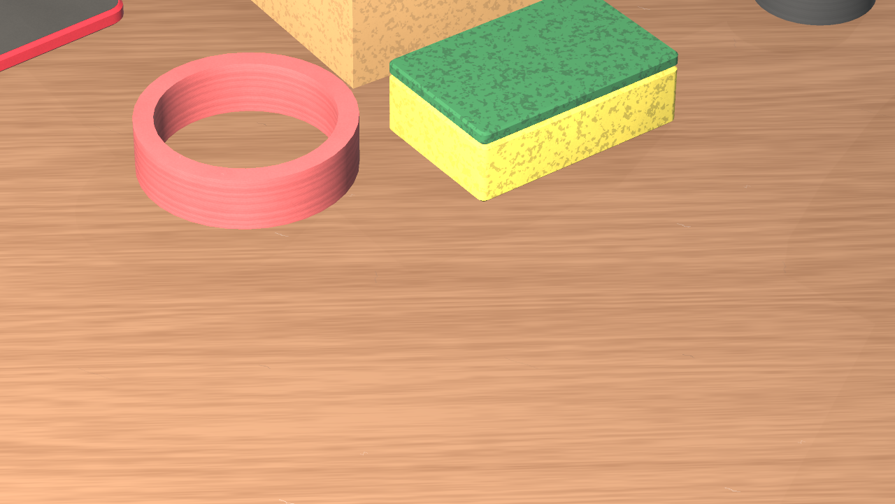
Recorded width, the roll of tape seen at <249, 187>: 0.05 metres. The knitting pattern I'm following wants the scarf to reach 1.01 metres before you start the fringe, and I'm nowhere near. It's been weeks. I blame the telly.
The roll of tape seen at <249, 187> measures 0.05 metres across.
